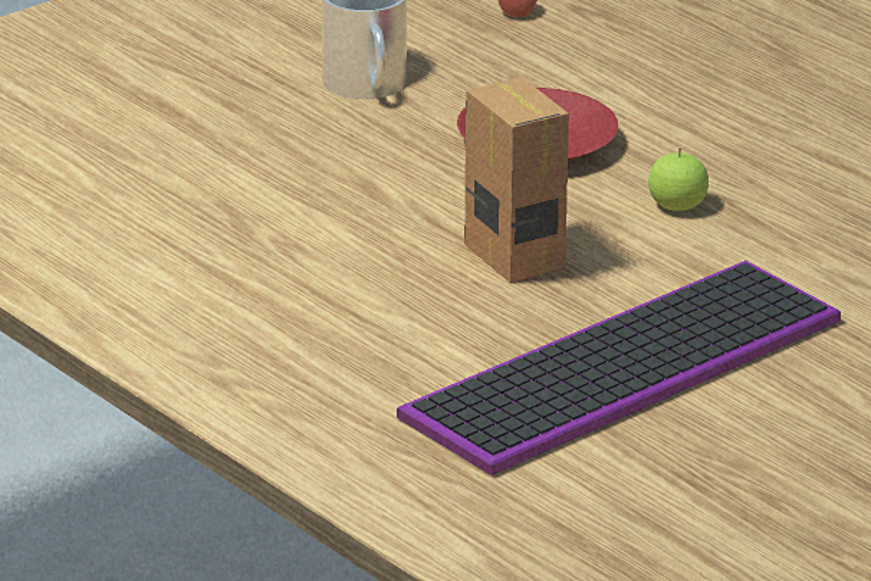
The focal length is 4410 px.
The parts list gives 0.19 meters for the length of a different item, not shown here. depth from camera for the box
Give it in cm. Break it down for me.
Physical size ≈ 19.3 cm
Edge pixels: (515, 281), (517, 78)
Size in pixels = √((517 − 515)² + (281 − 78)²) = 203 px
Distance = focal length × physical size / size in pixels = 4410 × 19.3 / 203 = 419.3 cm
